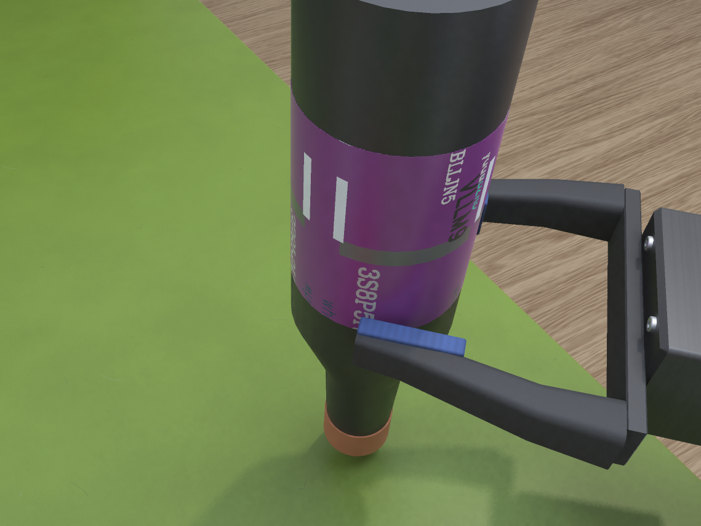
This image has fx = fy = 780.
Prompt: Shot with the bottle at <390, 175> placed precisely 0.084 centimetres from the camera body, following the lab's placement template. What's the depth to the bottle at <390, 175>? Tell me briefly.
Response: 0.084 centimetres can't be right. It looks like about 19.9 centimetres.

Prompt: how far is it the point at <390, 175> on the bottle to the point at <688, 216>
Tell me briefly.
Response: Straight line: 12 centimetres.

